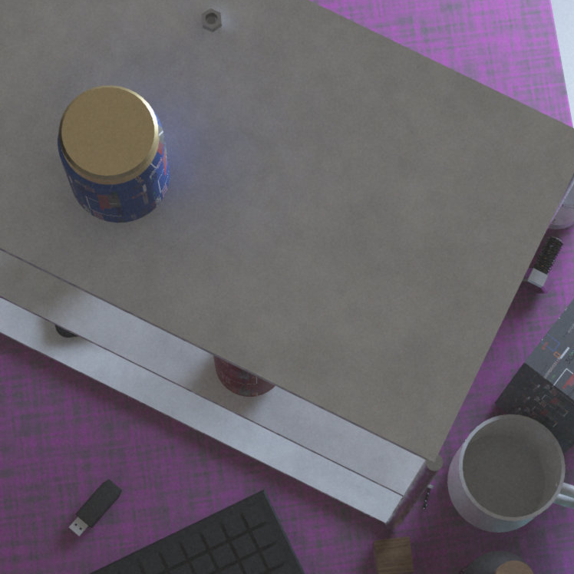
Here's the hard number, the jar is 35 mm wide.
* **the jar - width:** 35 mm
